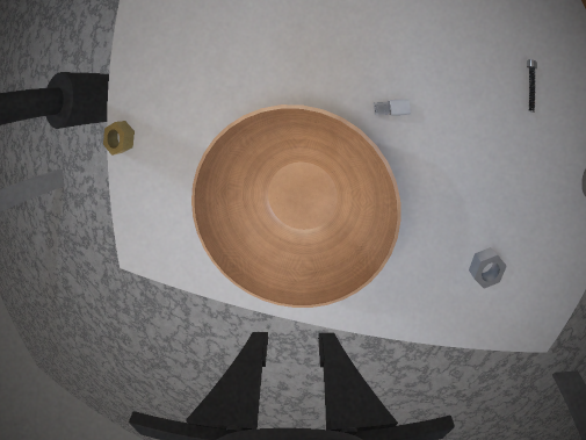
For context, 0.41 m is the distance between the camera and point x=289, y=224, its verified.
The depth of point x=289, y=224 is 0.41 m.
